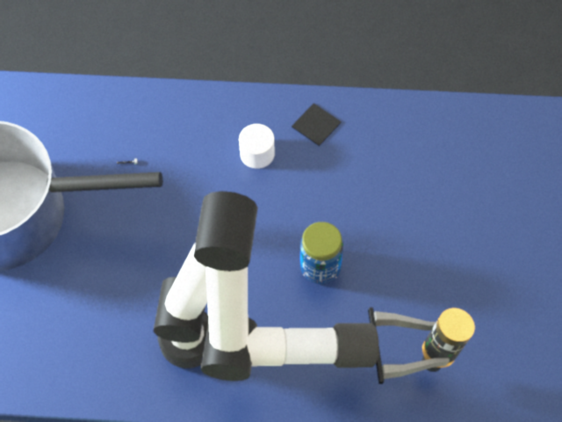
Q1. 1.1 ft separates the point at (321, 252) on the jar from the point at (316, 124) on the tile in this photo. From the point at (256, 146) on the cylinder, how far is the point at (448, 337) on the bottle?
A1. Straight line: 1.7 ft.

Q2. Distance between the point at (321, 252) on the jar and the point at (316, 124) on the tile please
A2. I'll go with the given 1.1 ft.

